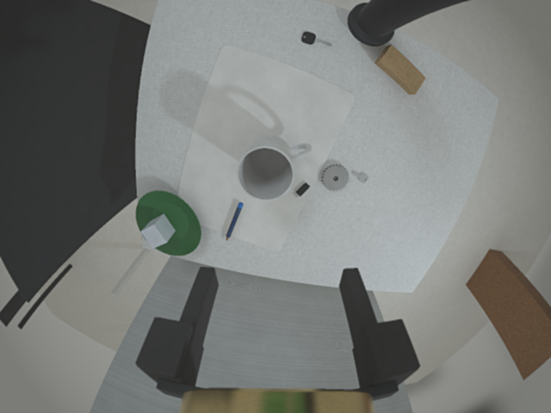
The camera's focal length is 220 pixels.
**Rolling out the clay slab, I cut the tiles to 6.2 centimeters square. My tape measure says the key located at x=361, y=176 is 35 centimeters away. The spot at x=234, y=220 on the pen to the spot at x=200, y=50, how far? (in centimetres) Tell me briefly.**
Straight line: 29.3 centimeters.

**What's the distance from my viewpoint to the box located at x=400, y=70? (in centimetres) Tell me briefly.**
The camera is 25.1 centimeters from the box located at x=400, y=70.

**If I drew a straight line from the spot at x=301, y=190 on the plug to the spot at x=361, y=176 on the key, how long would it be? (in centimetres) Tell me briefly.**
I get 10.3 centimeters.

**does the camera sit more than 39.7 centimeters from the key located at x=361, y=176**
Nope

